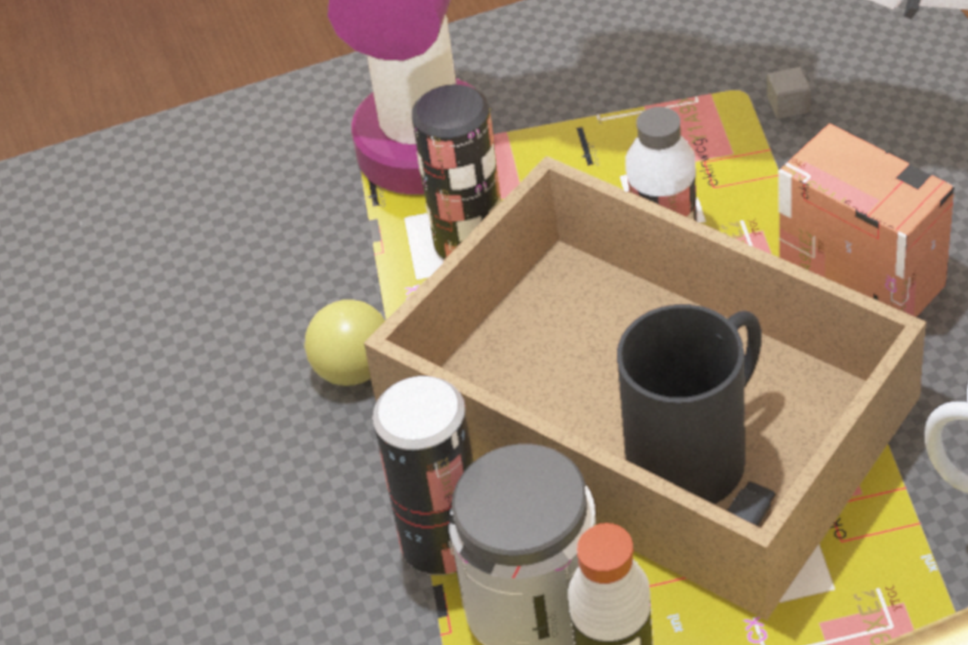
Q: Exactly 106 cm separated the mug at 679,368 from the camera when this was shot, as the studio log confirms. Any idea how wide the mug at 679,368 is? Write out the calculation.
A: Distance: about 106.0 cm, as given
Edges: (620, 393), (745, 410)
Size in pixels = sqrt((745 - 620)^2 + (410 - 393)^2) = 126 px
Focal length: about 1970 px
Real size = distance * size in pixels / focal length = 106.0 * 126 / 1970 = 6.8 cm
